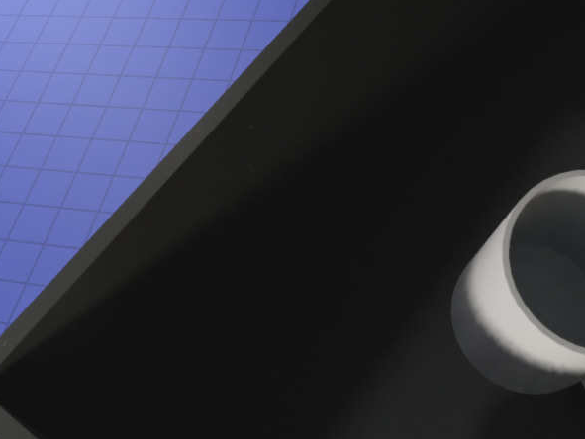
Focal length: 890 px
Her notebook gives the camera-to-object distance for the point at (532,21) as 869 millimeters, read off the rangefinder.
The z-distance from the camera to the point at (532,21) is 869 millimeters.
